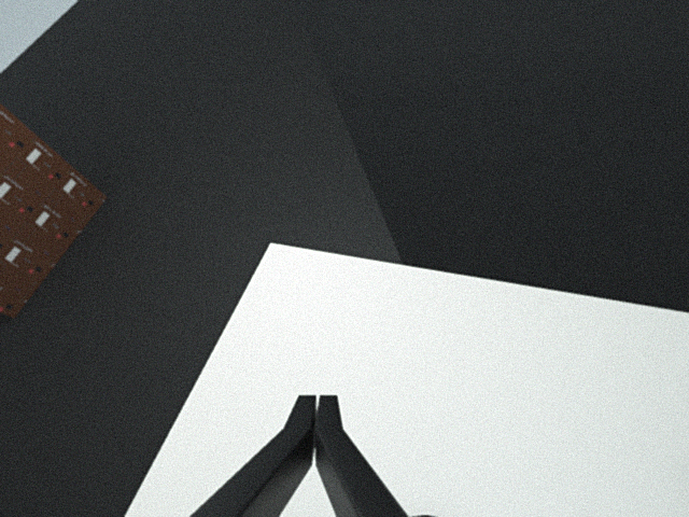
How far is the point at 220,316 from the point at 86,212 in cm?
103.7 centimeters
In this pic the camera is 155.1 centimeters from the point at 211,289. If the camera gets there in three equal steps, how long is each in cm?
51.7 centimeters
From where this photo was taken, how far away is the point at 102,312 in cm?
166.6 centimeters
